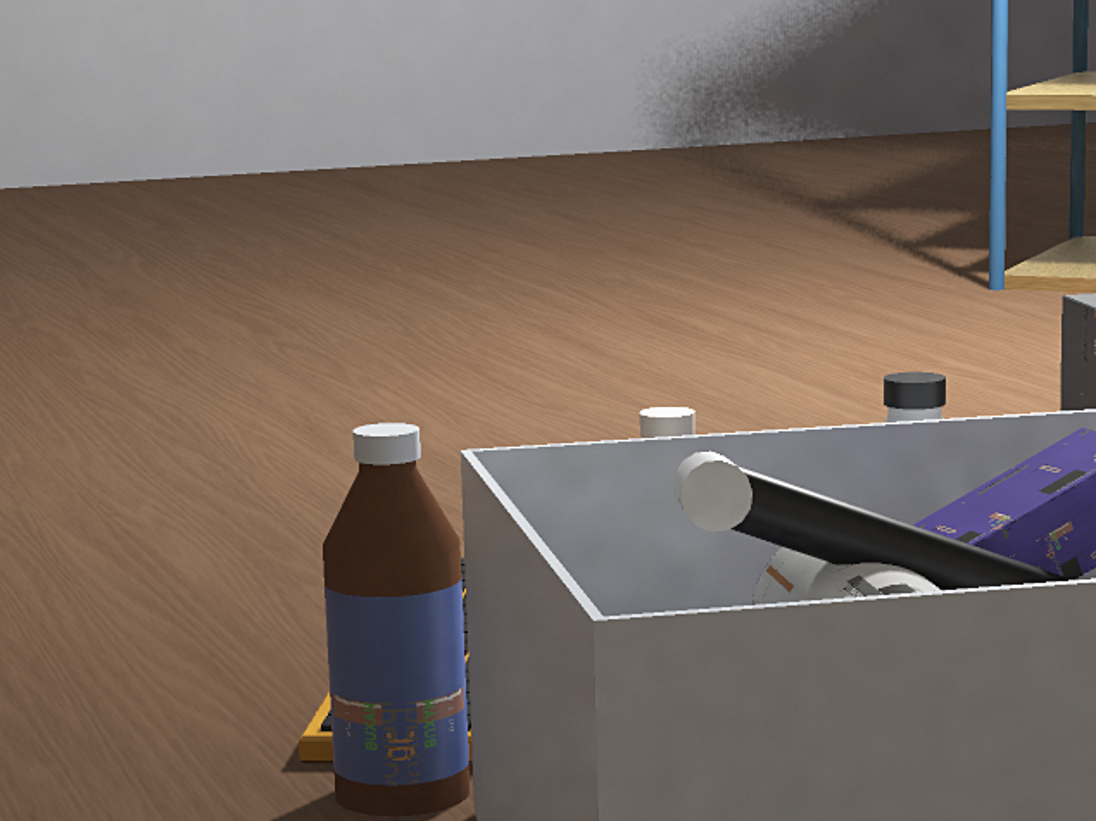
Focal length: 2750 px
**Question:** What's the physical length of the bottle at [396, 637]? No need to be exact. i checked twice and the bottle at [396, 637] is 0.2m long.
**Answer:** 0.2m

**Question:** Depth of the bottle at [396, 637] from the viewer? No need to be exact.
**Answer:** 1.4m

